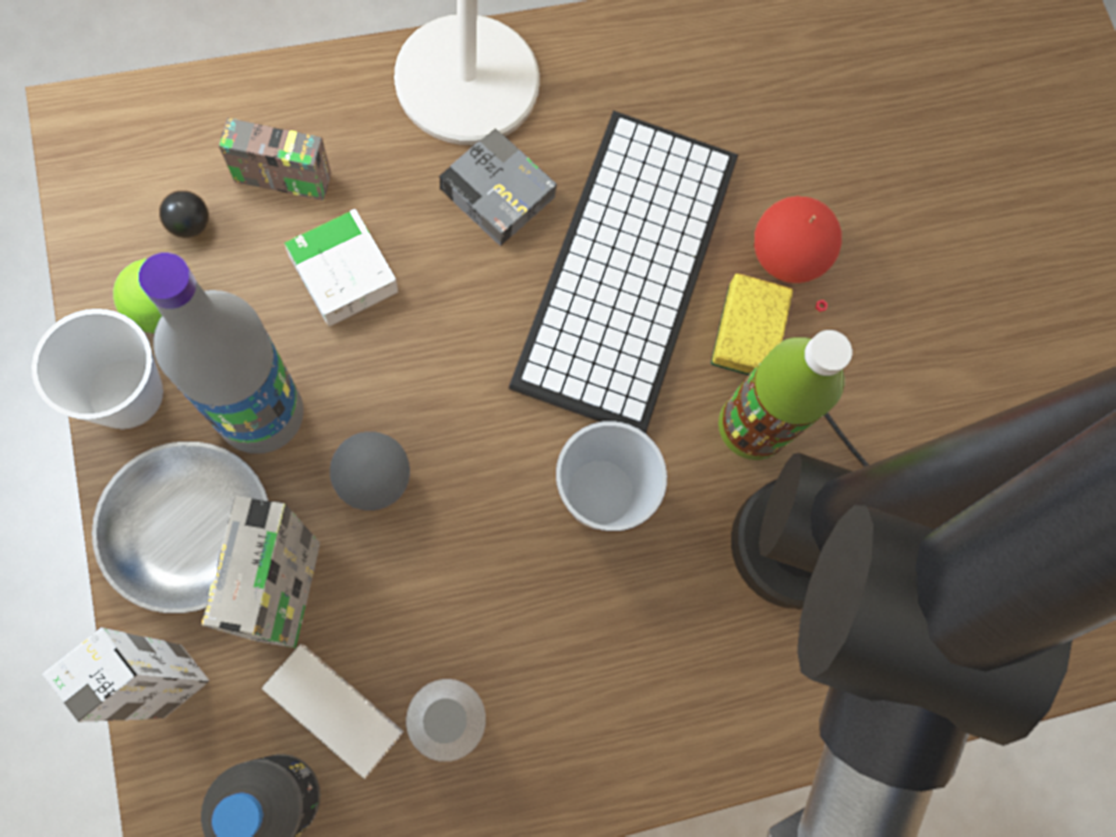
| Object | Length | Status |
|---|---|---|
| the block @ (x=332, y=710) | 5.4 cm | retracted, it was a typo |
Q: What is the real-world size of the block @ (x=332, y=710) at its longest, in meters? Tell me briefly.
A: My estimate is 0.109 m.
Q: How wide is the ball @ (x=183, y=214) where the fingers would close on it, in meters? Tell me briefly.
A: I'd estimate 0.041 m.
